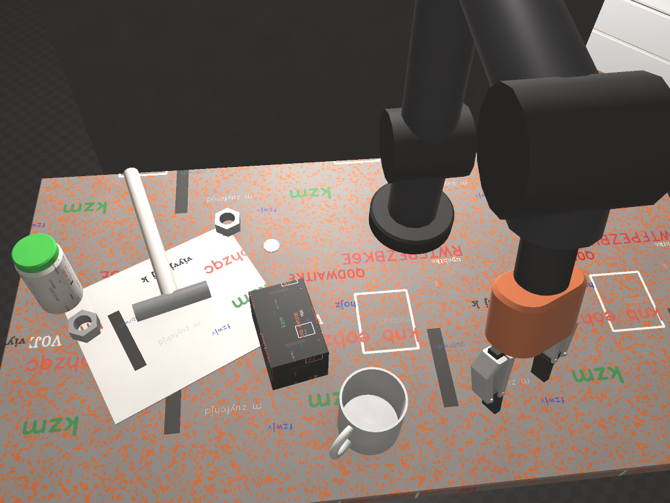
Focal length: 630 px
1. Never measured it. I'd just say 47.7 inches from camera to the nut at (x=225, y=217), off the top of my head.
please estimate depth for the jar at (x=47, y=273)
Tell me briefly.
Estimated at 32.9 inches.
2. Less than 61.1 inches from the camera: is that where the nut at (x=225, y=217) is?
yep
